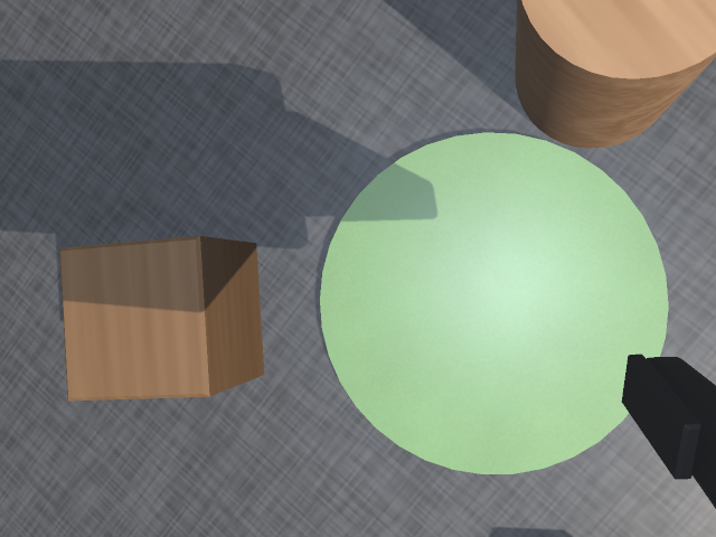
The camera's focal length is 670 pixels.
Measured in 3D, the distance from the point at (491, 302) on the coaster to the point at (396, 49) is 3.1 in.
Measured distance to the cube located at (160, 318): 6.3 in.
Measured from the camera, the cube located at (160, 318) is 6.3 in away.
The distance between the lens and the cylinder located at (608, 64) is 4.5 in.
